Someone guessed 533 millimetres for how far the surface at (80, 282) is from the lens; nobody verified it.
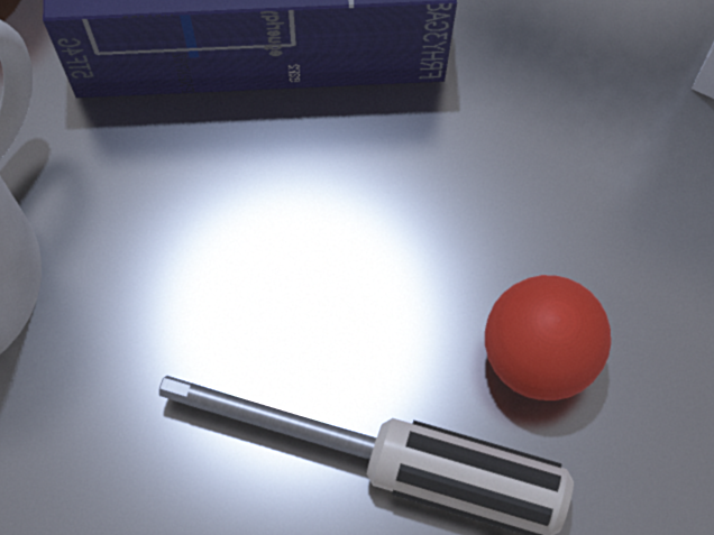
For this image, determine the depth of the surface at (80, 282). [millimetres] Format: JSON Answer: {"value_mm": 468}
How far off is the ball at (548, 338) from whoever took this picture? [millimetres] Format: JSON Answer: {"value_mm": 420}
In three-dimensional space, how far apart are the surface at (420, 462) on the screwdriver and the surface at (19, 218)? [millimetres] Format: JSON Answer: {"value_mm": 160}
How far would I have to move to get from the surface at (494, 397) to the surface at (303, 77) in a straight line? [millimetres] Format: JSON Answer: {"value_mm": 140}
